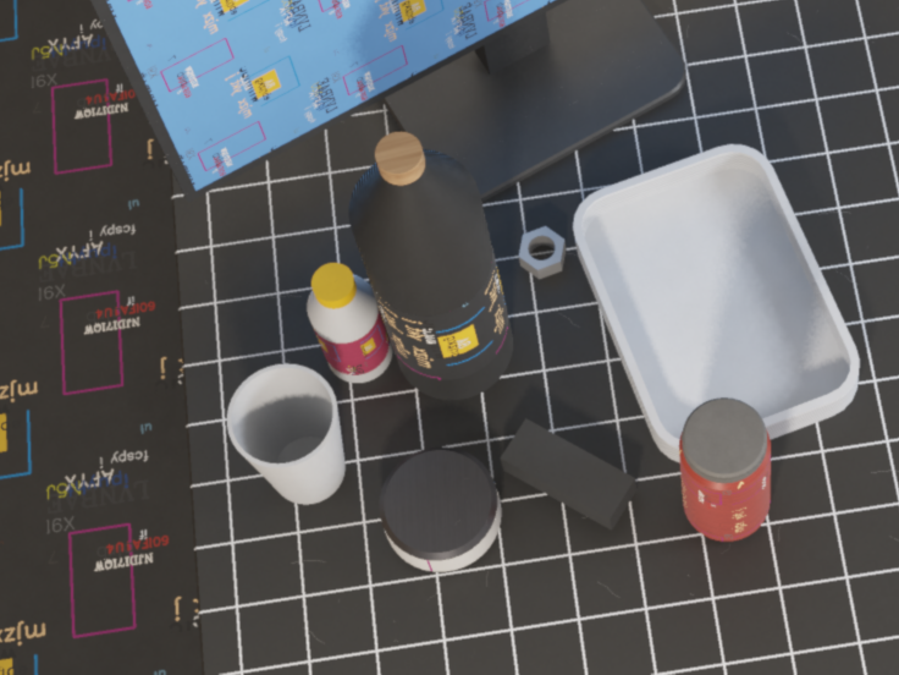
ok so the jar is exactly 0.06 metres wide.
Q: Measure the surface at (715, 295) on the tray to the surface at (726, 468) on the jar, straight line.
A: 0.23 metres
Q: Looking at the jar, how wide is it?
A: 0.06 metres
